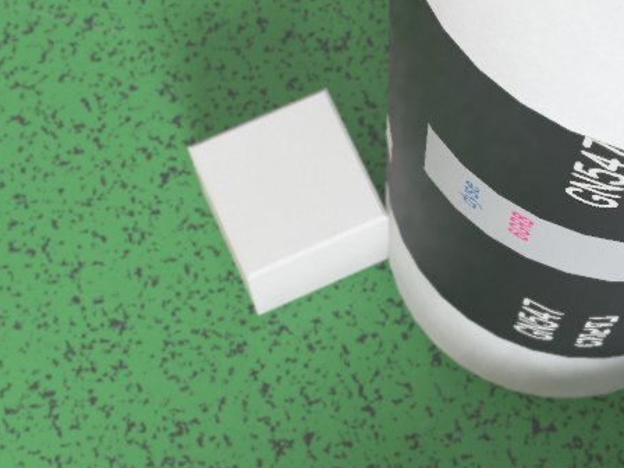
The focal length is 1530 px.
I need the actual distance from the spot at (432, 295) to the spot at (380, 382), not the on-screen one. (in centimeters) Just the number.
3.6
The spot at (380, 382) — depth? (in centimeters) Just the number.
32.5
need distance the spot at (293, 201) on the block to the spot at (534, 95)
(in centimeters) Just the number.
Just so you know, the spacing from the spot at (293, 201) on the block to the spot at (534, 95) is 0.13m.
13
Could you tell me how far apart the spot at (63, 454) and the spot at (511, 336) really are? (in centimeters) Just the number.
10.1
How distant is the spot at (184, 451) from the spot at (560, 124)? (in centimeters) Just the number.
16.2
